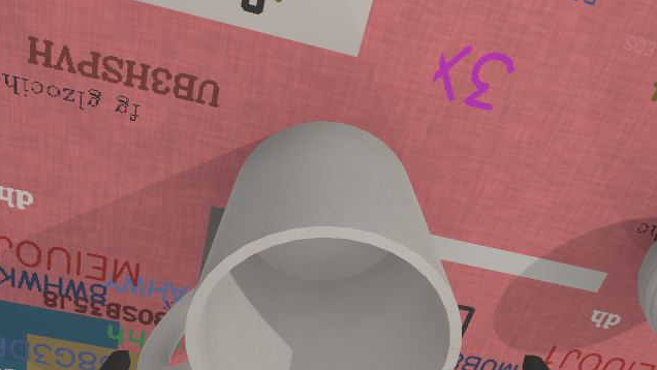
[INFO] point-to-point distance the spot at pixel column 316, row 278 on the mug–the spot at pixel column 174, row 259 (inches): 2.3
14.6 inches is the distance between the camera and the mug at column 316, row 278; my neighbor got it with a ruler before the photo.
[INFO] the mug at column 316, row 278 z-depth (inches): 14.6
